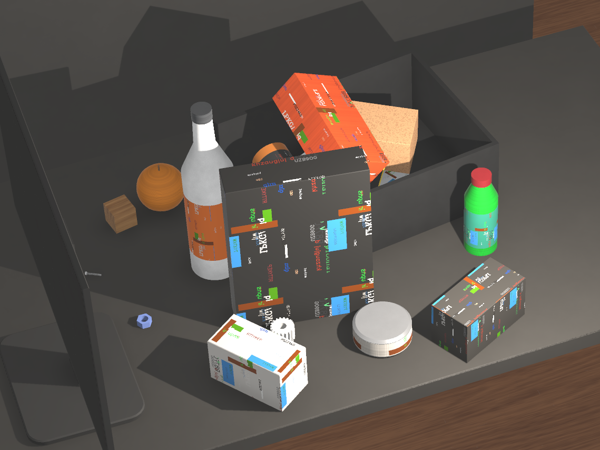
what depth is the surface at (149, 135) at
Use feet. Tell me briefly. Roughly 12.5 feet.
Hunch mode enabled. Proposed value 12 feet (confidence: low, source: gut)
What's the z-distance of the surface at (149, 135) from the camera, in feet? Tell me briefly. The camera is 12.5 feet from the surface at (149, 135).
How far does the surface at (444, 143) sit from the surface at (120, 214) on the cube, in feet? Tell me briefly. Close to 1.7 feet.
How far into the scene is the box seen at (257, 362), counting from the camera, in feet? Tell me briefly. About 10.1 feet.
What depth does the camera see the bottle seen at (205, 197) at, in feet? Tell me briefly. Estimated at 10.5 feet.
